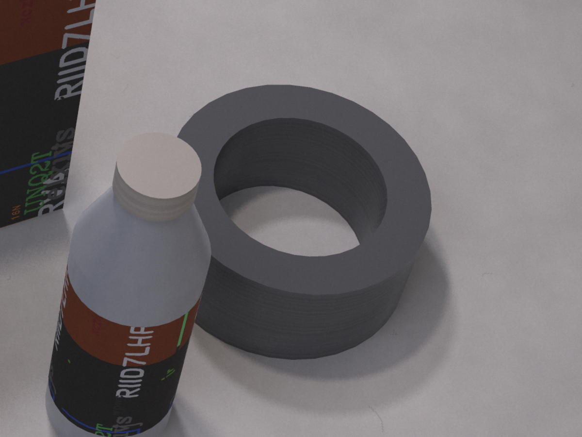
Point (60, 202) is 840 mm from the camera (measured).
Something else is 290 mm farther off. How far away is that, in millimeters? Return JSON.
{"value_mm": 1130}
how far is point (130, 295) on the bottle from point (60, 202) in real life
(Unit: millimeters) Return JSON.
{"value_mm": 162}
